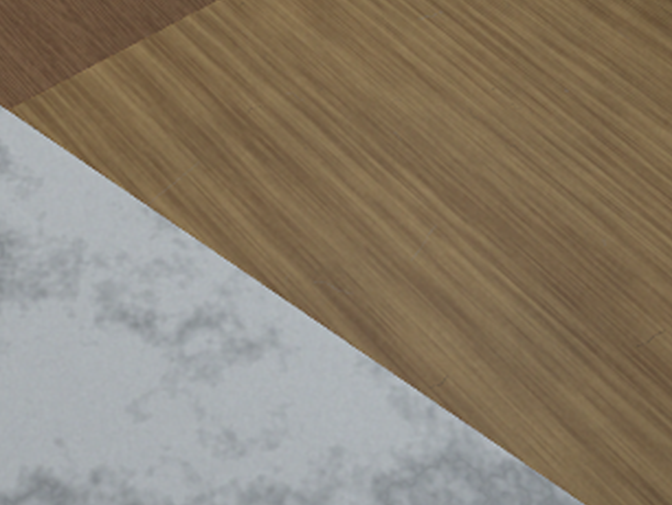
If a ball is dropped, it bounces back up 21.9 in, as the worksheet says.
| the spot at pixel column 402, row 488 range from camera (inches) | 16.6 |
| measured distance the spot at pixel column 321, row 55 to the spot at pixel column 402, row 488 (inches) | 9.8 |
